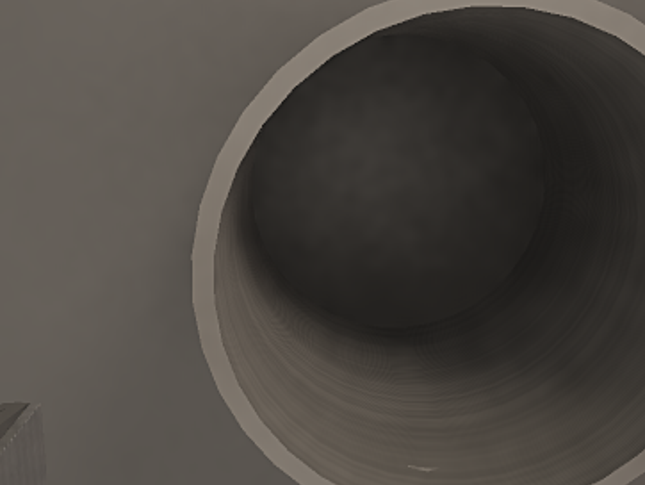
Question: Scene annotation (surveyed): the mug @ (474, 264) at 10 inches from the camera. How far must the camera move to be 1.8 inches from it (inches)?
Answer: 8.2 inches

